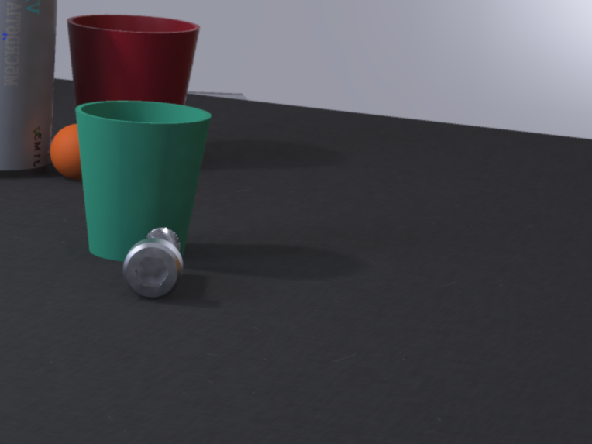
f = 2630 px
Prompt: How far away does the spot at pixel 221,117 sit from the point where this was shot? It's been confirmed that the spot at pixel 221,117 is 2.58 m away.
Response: 2.58 m

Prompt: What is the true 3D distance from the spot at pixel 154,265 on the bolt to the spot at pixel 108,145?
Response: 0.13 m

